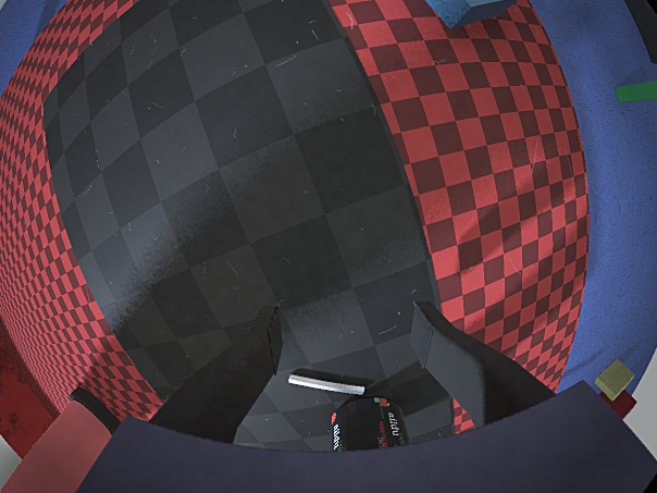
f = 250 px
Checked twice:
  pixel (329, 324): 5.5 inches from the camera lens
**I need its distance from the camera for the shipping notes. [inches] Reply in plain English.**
The depth is 5.5 inches.

